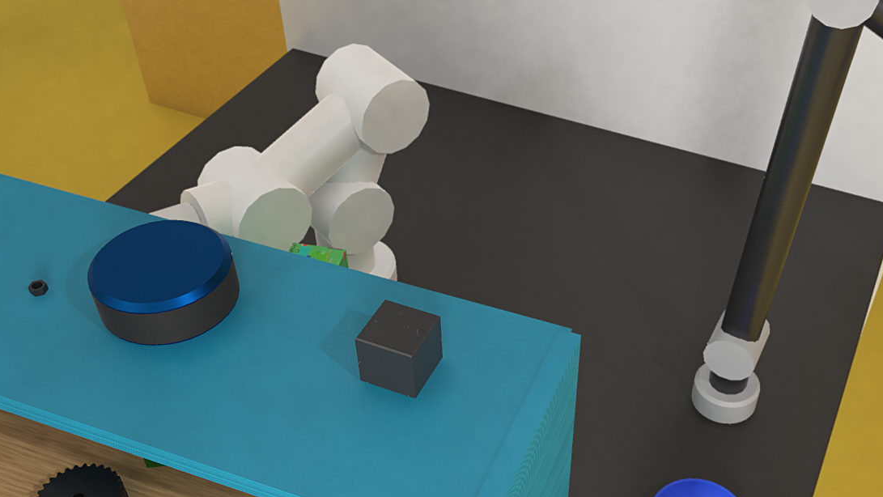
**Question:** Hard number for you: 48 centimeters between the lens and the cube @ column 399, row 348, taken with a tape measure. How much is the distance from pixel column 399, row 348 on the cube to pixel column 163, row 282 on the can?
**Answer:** Straight line: 13.1 centimeters.

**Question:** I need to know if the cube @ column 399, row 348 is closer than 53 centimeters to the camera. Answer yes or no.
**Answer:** yes

